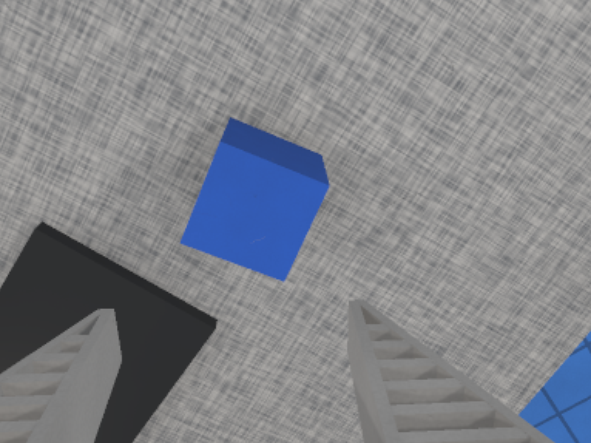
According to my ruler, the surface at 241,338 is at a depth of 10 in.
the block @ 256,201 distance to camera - 7 in.
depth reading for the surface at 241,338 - 10 in.
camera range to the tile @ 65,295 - 9 in.
